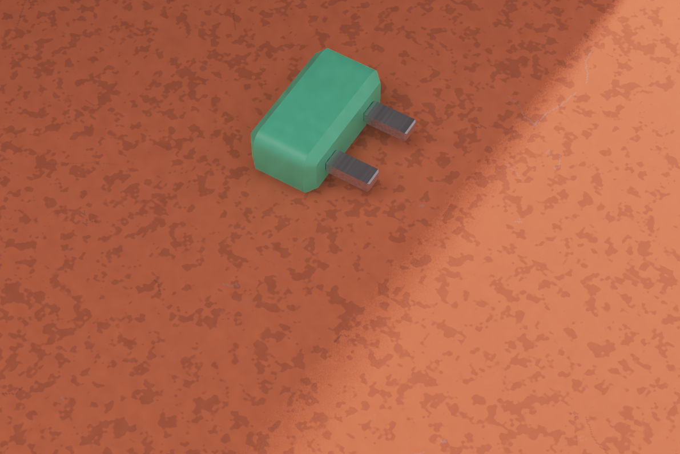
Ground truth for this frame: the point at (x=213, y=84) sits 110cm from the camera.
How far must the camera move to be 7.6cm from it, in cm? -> 102.4
